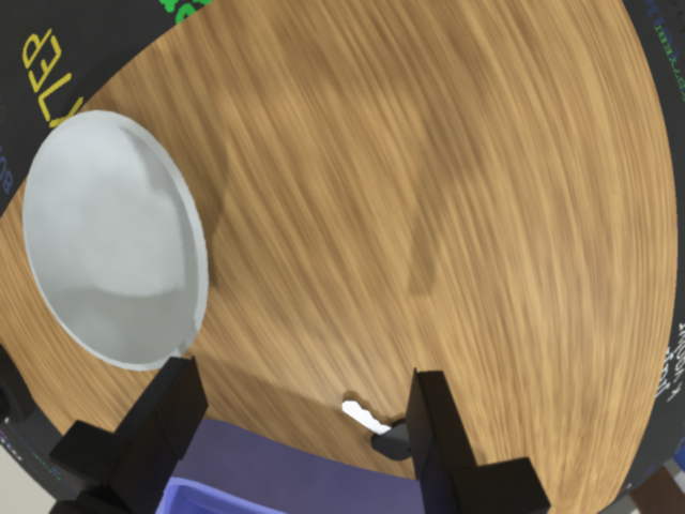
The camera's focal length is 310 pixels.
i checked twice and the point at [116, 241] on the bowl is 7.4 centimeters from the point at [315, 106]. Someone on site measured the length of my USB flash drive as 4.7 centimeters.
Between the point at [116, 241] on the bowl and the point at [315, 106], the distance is 7.4 centimeters.
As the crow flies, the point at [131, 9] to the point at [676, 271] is 23.7 centimeters.
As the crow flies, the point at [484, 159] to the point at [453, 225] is 2 centimeters.
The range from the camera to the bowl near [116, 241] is 8.3 centimeters.
